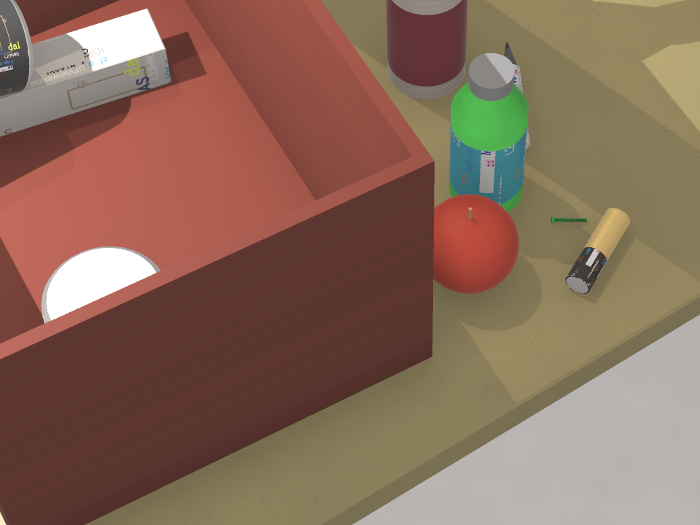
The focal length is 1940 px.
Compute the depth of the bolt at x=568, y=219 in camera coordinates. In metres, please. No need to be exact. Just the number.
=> 1.36
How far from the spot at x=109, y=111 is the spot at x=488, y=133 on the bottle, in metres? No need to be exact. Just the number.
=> 0.3
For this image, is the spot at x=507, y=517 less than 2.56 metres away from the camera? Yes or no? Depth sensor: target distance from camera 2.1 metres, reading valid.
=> yes
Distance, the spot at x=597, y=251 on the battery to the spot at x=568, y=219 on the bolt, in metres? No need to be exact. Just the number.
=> 0.04
